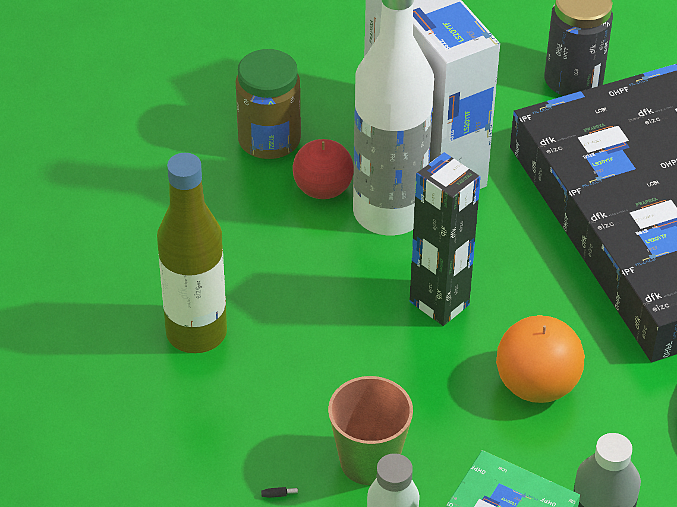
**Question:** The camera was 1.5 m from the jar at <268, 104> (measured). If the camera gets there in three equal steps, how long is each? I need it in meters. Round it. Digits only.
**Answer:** 0.5

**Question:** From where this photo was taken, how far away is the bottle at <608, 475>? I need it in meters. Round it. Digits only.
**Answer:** 1.2

